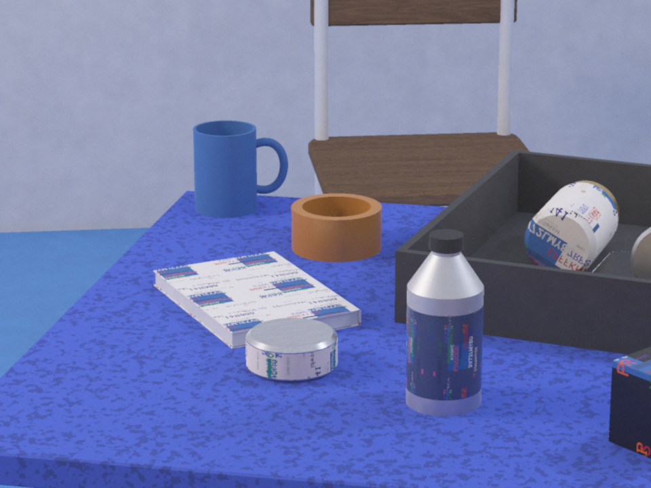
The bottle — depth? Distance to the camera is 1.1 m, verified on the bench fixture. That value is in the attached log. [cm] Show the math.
Depth = 110.0 cm (your figure)
No estimate is needed, so the answer is 110.0 cm.
